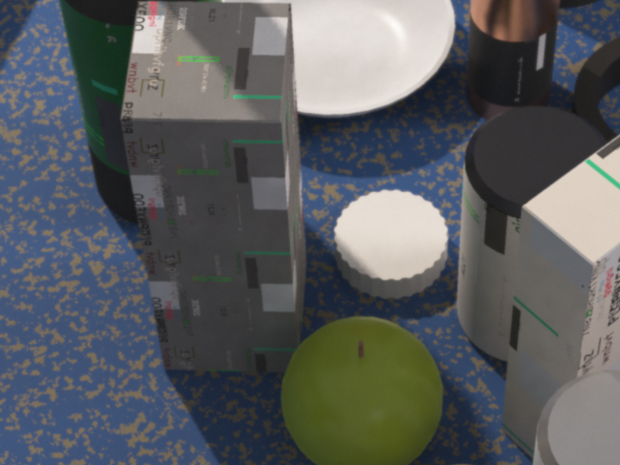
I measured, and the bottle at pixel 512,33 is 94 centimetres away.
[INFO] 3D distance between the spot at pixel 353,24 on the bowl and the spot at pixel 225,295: 24.1 centimetres
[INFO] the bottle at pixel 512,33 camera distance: 94 centimetres
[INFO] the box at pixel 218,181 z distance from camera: 79 centimetres
